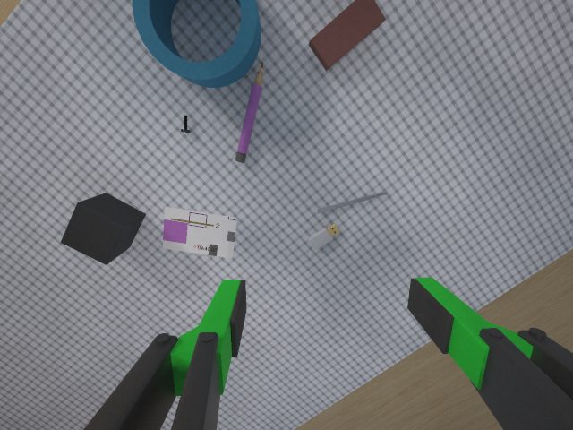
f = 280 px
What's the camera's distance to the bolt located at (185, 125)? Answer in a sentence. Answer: The distance from the camera to the bolt located at (185, 125) is 11.7 inches.
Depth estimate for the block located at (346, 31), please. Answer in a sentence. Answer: The camera is separated from the block located at (346, 31) by 10.5 inches.
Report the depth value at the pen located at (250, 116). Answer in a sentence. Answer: The z-distance from the camera to the pen located at (250, 116) is 11.5 inches.
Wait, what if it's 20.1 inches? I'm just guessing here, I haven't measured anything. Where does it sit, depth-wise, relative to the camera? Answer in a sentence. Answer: The pen located at (250, 116) sits 11.5 inches from the camera.
